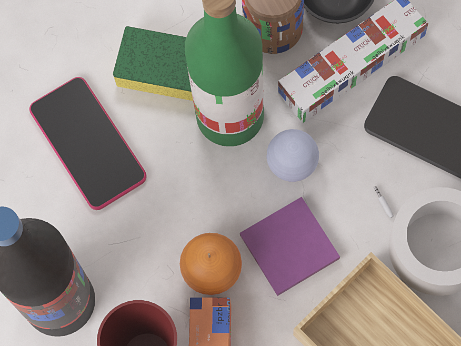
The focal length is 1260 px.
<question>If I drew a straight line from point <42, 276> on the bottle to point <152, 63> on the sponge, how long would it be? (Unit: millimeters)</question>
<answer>336 millimetres.</answer>
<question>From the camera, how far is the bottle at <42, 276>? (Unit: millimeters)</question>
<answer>1135 millimetres.</answer>
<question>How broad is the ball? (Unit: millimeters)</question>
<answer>55 millimetres.</answer>
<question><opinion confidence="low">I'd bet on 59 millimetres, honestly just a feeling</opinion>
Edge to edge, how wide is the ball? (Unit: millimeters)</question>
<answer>55 millimetres.</answer>
